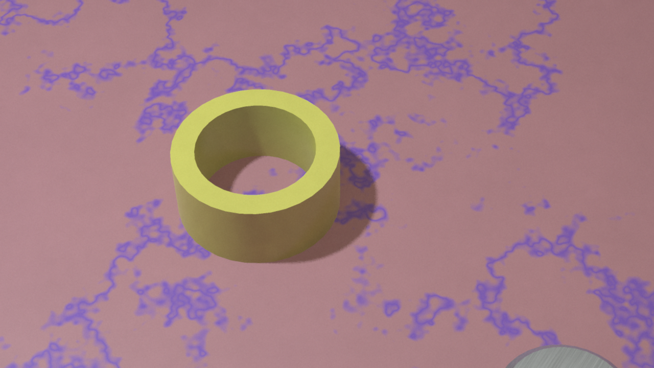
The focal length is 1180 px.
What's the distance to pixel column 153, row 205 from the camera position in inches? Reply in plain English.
Close to 30.3 inches.

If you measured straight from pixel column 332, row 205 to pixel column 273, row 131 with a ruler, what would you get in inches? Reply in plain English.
Somewhere around 2.8 inches.

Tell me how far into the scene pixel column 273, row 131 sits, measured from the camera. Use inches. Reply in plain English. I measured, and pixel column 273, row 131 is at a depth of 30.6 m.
It looks closer to 30.6 inches, so I'd double-check that 30.6 m.

